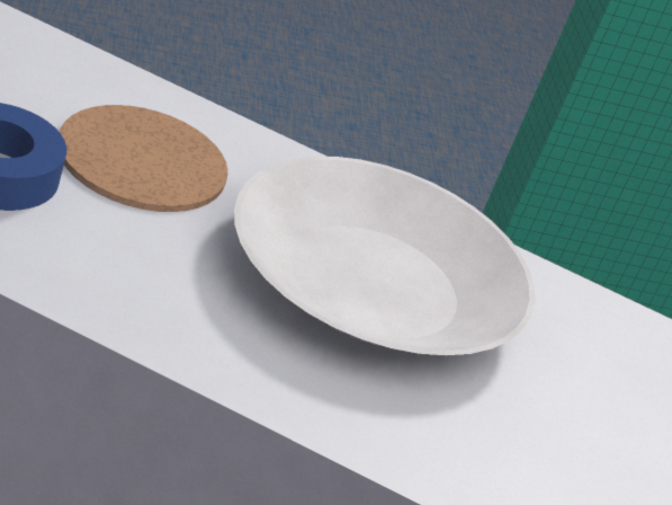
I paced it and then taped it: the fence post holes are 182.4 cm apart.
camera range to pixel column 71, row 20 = 305.2 cm
